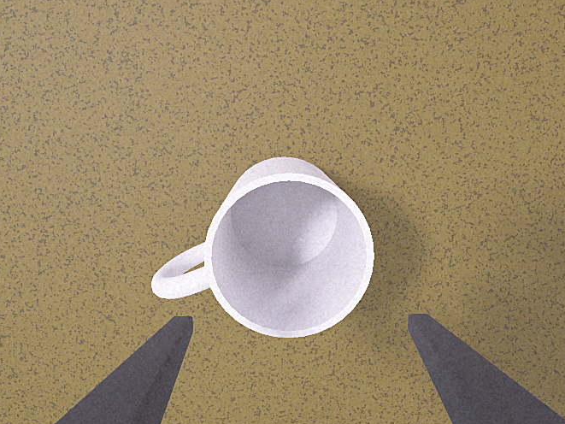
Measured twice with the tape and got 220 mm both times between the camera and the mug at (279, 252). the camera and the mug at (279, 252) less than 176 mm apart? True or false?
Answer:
false
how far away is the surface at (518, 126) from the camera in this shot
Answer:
The surface at (518, 126) sits 215 mm from the camera.
